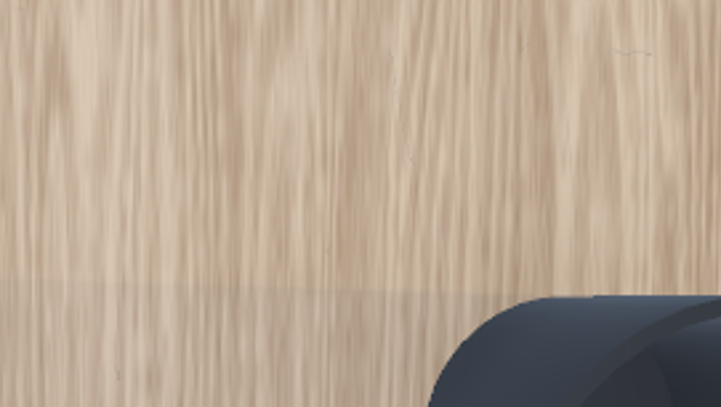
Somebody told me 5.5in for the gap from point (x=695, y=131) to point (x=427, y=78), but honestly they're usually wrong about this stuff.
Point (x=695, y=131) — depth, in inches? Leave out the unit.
12.1

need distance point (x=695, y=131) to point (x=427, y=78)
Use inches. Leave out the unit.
2.5

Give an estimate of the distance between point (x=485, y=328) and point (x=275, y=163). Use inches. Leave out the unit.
2.2

